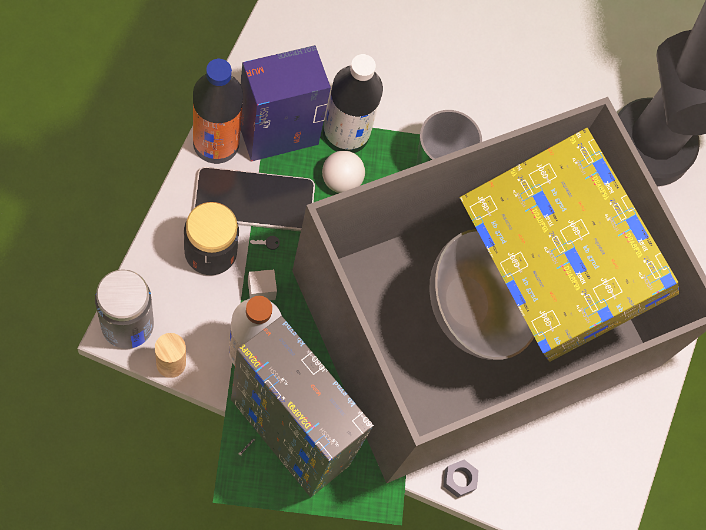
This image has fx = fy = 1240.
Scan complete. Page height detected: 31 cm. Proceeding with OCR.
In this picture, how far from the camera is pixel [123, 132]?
236 cm

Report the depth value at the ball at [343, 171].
162 cm

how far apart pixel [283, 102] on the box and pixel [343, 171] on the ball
14 cm

